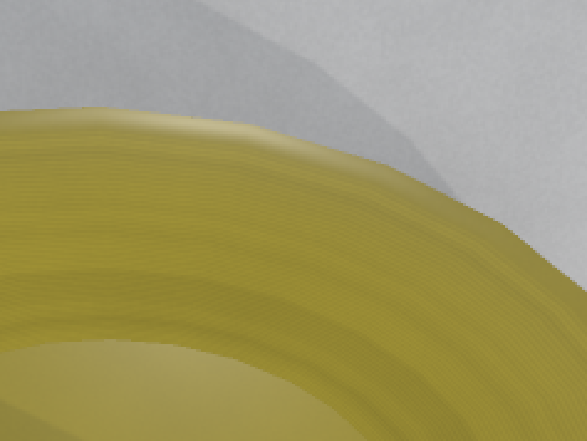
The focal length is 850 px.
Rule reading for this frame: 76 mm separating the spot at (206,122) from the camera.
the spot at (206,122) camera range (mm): 76
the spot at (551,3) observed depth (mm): 91
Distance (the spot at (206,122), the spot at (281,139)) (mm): 7
